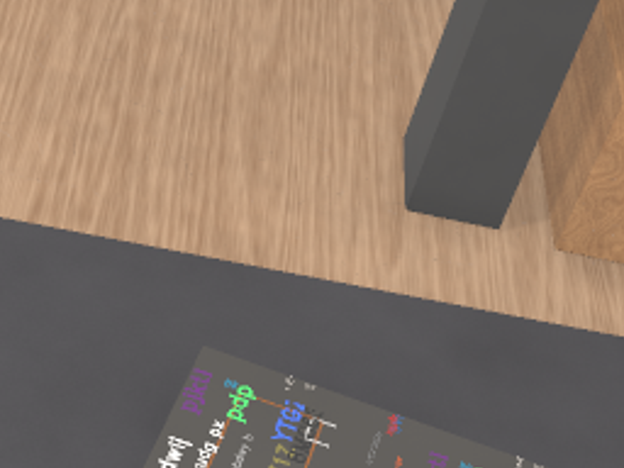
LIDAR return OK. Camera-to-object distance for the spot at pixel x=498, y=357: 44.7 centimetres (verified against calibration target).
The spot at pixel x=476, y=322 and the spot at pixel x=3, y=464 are 14.5 centimetres apart.
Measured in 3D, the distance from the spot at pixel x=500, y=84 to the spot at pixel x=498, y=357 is 103.3 centimetres.
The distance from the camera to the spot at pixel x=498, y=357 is 44.7 centimetres.
